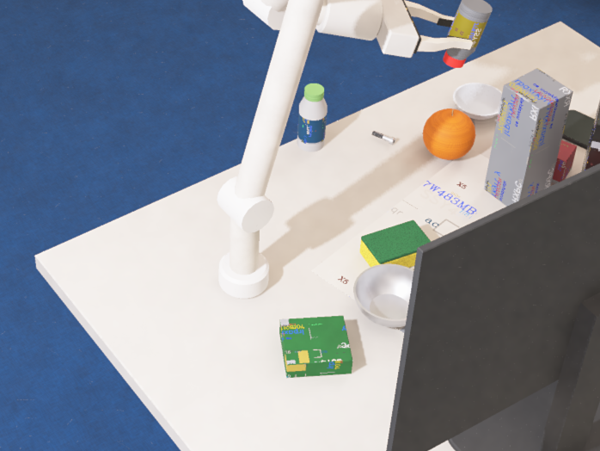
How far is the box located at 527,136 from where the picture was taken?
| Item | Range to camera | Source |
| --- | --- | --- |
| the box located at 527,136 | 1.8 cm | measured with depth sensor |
That 1.8 cm doesn't fit this picture. I'd estimate 1.82 metres.
